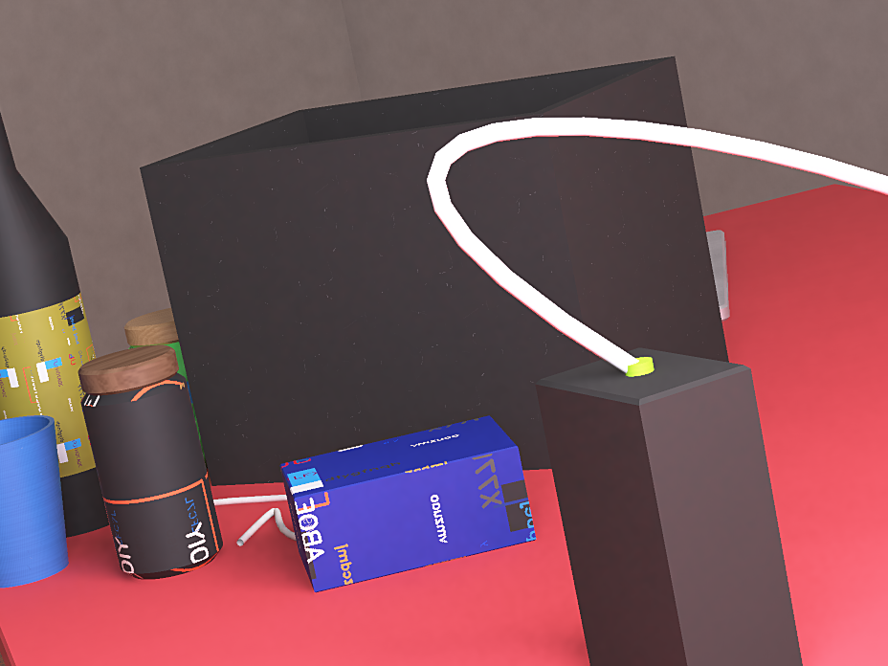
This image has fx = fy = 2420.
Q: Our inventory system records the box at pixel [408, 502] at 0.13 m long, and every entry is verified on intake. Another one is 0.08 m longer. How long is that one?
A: 0.21 m.
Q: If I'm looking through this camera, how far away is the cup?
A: Approximately 1.46 m.
